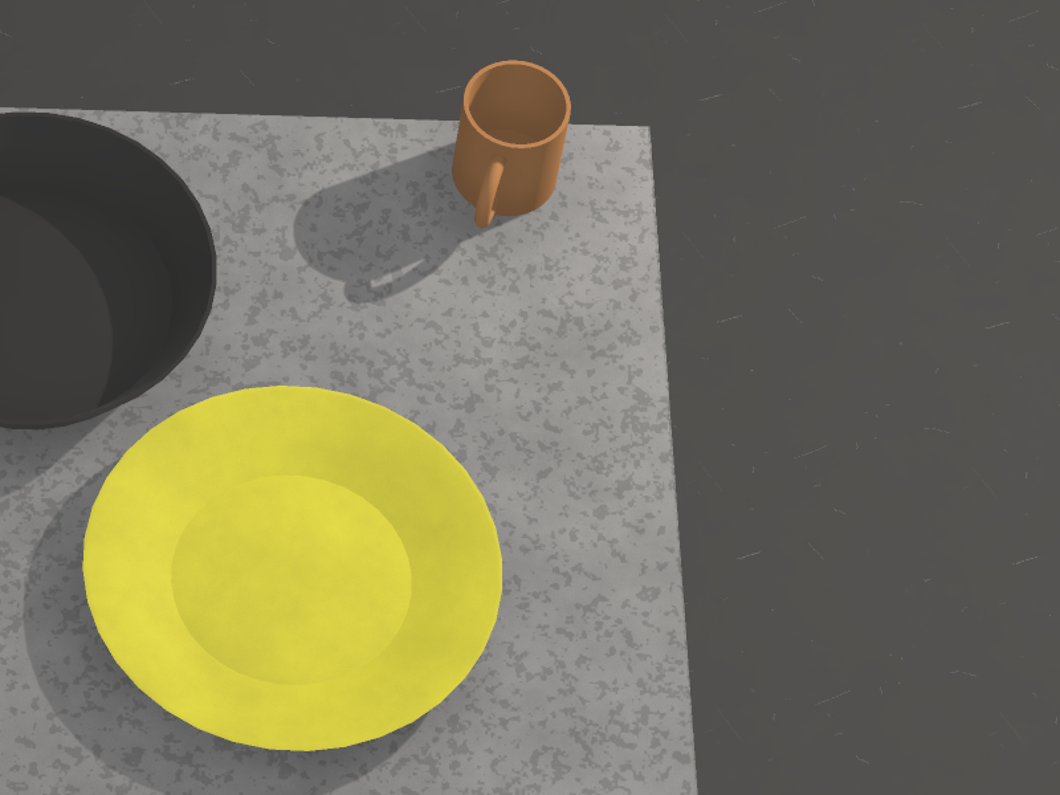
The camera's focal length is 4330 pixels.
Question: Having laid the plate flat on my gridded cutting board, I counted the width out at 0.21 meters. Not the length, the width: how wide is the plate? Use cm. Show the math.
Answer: Actual size = 21.0 cm, as given
Answer: 21.0 cm
